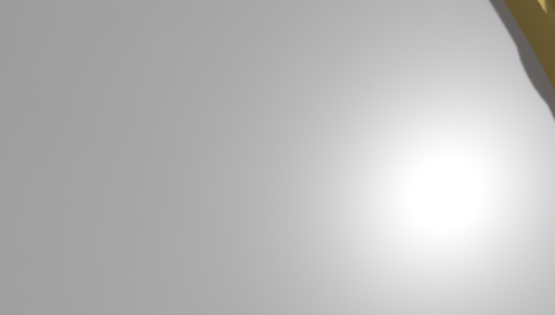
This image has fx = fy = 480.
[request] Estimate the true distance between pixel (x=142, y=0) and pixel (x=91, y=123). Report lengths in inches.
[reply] 2.2
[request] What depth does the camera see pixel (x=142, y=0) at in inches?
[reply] 7.1
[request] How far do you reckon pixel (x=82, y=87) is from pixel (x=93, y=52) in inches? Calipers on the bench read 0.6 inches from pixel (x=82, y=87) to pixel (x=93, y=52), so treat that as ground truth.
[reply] 0.6
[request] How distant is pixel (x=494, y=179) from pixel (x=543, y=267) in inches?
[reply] 1.4
